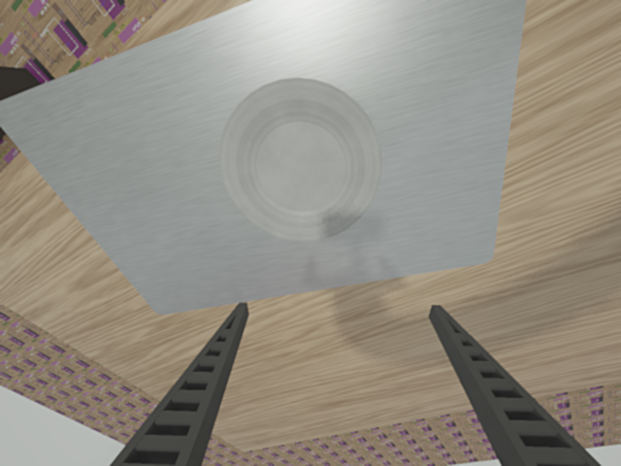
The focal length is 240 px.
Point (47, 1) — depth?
100.5 cm
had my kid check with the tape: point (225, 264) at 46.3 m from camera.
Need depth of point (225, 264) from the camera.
I think there's been a mix-up: it looks like 46.3 cm, not 46.3 m.
